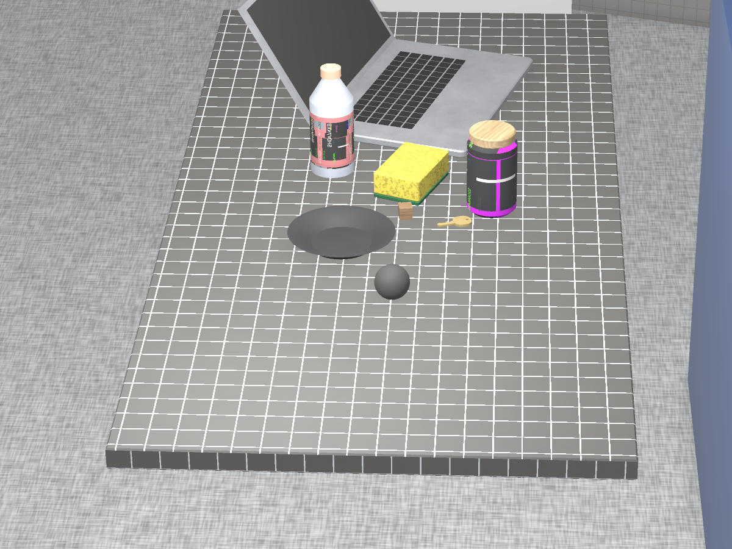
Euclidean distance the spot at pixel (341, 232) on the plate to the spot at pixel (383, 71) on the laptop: 0.52 meters.
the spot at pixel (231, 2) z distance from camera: 6.05 meters.
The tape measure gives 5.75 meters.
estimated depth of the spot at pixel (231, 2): 5.75 meters.
